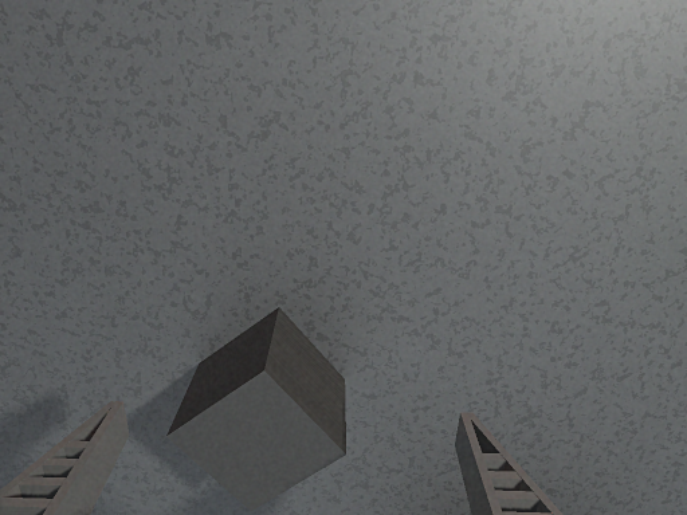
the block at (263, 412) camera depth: 15.7 cm.
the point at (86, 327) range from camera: 19.1 cm.
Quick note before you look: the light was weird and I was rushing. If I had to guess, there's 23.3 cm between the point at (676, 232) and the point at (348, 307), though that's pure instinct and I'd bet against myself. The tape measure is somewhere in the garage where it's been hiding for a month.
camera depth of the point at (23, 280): 18.4 cm.
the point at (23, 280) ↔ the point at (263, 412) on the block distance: 10.3 cm.
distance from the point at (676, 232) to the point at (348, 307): 11.9 cm.
